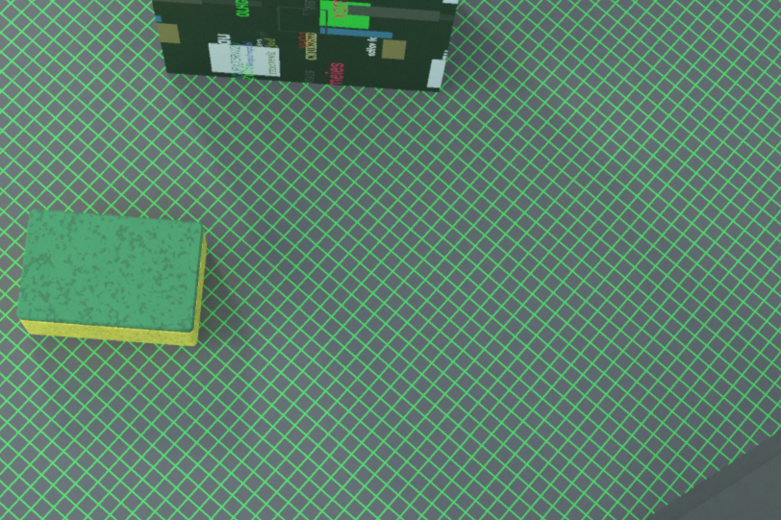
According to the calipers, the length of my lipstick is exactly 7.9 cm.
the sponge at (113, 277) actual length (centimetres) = 9.6
